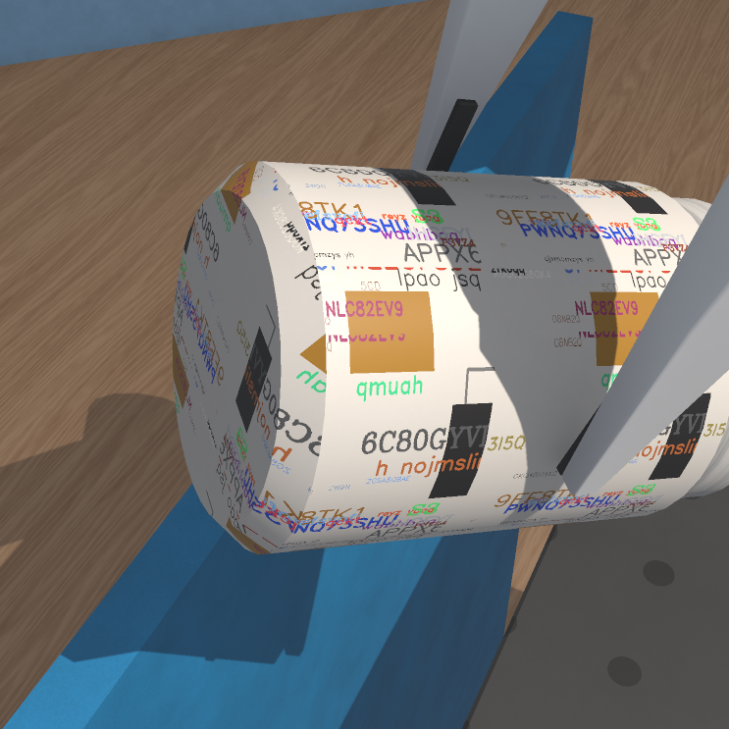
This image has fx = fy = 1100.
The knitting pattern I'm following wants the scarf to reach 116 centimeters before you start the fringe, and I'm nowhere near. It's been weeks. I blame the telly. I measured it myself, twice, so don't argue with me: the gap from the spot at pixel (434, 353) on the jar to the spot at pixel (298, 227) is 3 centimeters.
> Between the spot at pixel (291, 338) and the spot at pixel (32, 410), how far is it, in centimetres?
137.6 cm
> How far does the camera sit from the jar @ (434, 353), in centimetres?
17.9 cm.
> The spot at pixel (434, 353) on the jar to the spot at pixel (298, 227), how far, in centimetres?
3 cm
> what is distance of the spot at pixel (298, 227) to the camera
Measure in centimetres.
It's 17.7 cm away.
